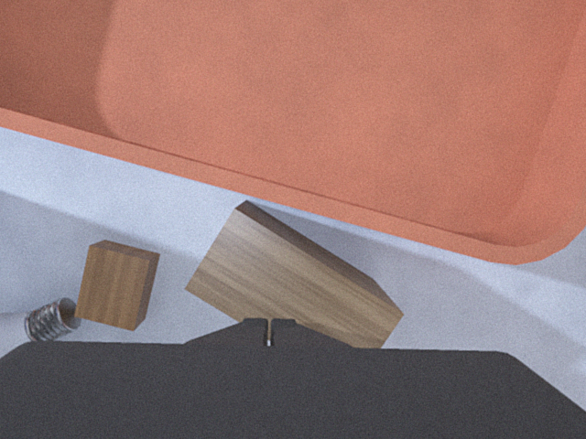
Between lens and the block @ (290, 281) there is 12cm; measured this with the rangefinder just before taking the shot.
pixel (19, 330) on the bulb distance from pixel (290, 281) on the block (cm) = 10.1
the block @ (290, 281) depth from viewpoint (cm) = 12
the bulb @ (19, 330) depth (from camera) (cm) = 14.3
